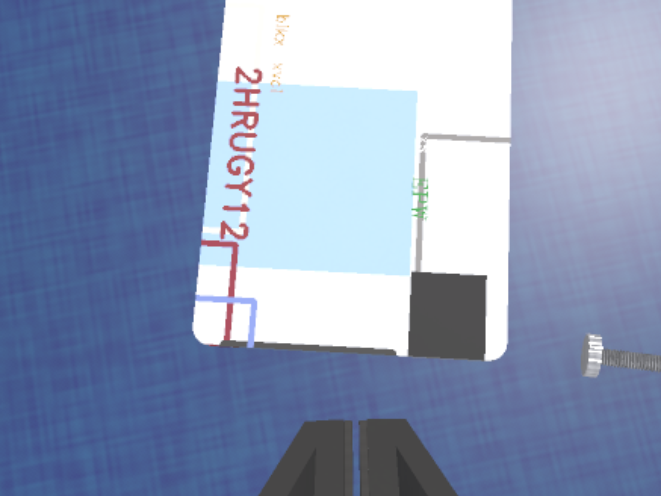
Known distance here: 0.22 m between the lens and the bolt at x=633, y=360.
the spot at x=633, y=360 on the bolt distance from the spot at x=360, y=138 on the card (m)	0.075
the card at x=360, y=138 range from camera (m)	0.239
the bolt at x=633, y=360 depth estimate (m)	0.22
